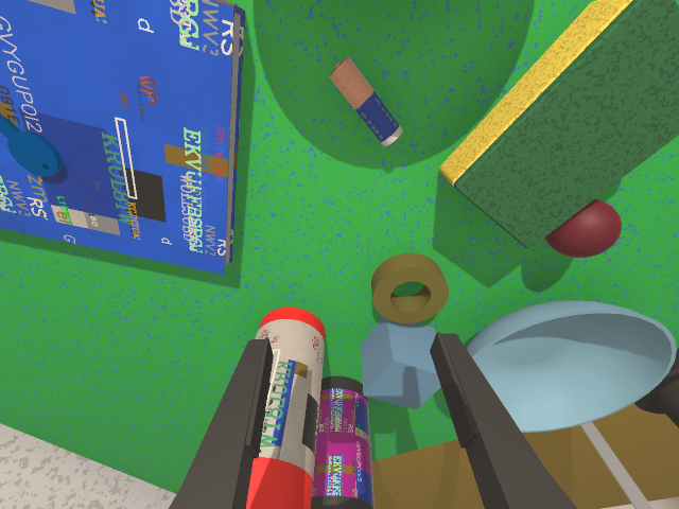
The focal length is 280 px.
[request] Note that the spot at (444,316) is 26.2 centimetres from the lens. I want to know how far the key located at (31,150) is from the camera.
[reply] About 16.7 centimetres
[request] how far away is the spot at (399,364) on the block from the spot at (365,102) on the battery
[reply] About 18.4 centimetres
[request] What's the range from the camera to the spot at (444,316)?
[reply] 26.2 centimetres
